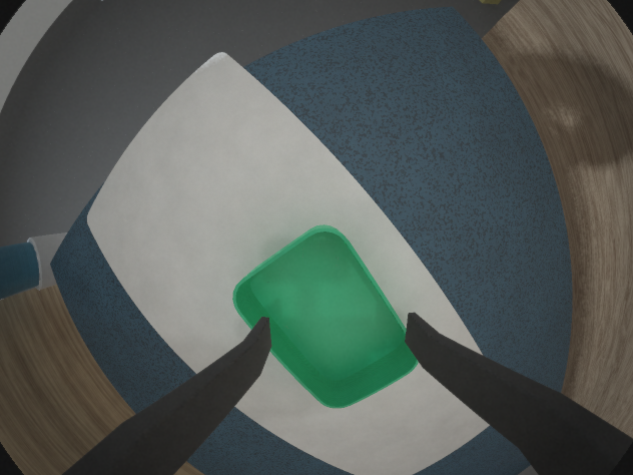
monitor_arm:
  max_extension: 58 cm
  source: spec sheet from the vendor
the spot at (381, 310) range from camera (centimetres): 18.7
